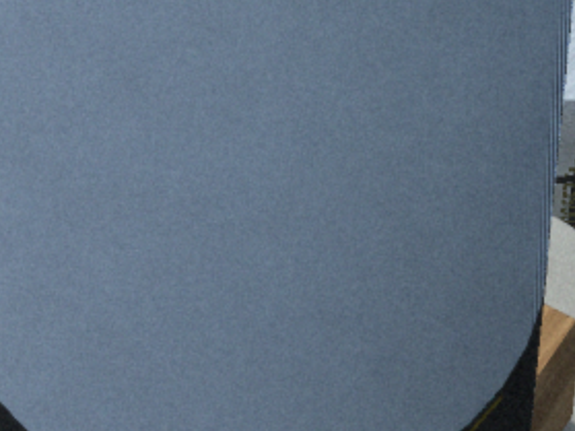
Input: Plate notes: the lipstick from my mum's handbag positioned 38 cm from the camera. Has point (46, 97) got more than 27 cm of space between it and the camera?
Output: Yes.
